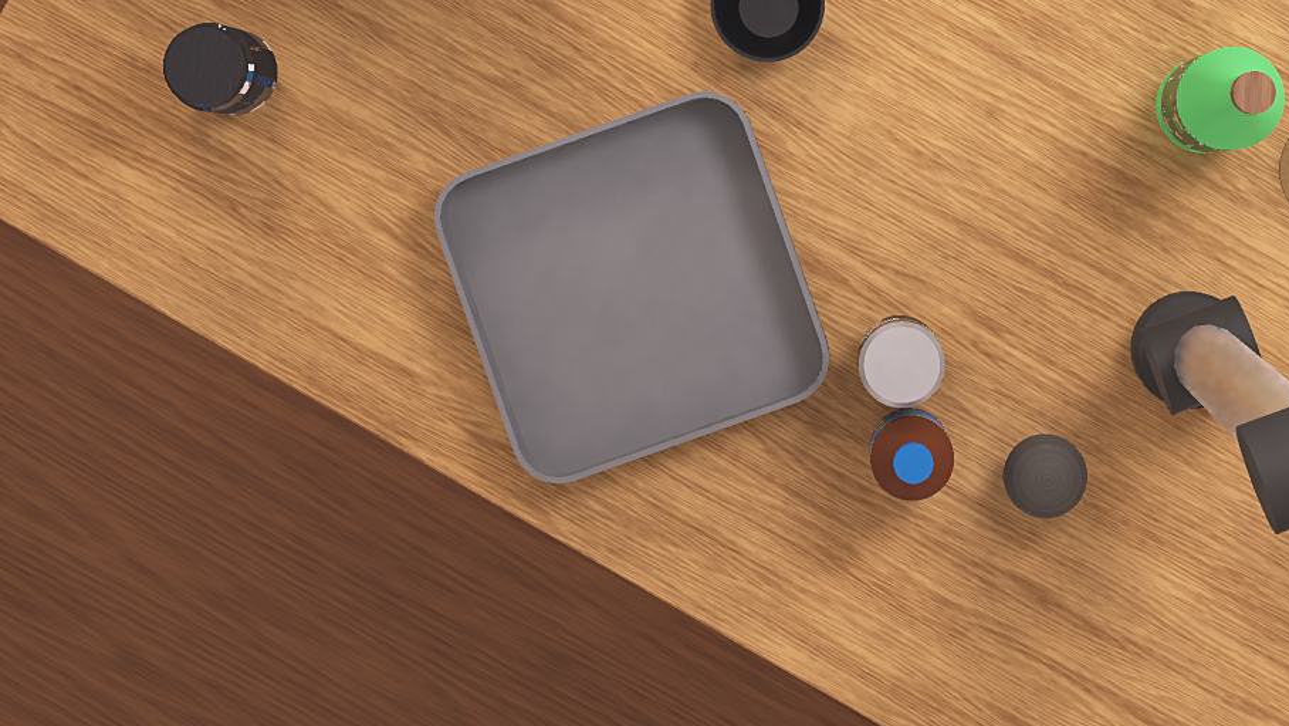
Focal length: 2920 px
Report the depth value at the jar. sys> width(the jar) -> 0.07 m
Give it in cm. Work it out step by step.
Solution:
True size = 7.0 cm (given)
Opposite edges: (208, 111), (231, 27)
Size in the image = √((231 − 208)² + (111 − 27)²) = 87 px
Depth = focal length × true size / size in the image = 2920 × 7.0 / 87 = 234.9 cm
